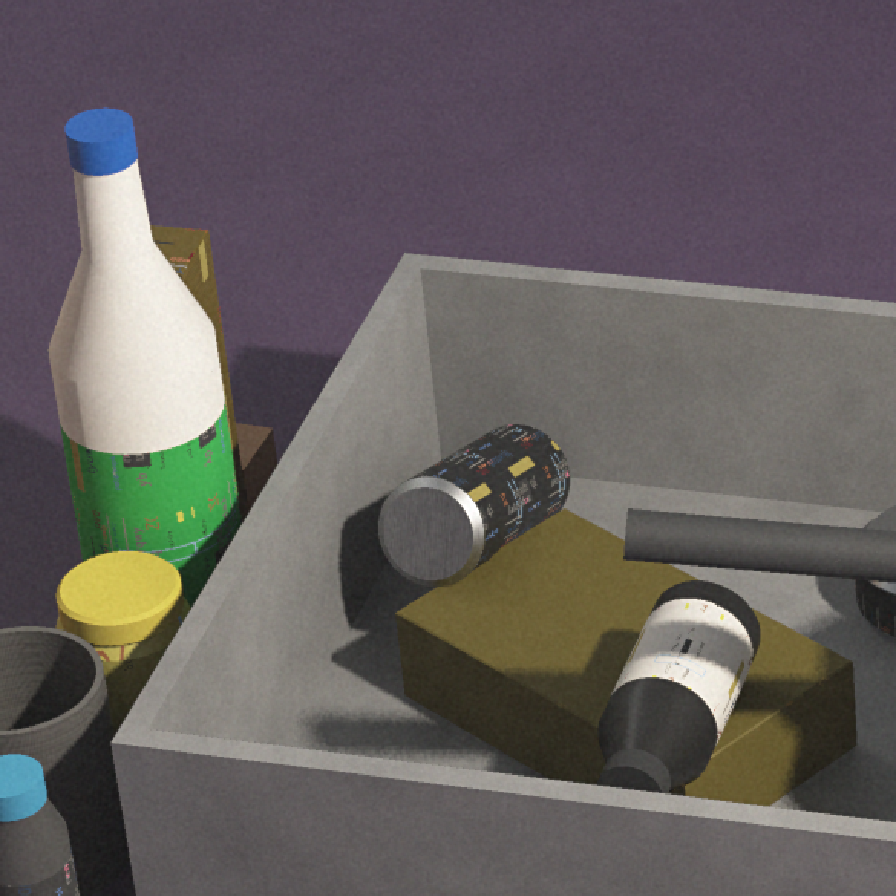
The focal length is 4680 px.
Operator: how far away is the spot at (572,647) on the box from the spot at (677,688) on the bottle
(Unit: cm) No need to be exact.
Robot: Approximately 13 centimetres
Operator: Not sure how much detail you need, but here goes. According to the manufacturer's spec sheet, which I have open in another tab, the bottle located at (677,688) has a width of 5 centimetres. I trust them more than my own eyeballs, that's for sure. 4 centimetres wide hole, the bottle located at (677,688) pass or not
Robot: Nope
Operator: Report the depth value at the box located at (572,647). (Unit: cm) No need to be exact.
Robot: Approximately 217 centimetres
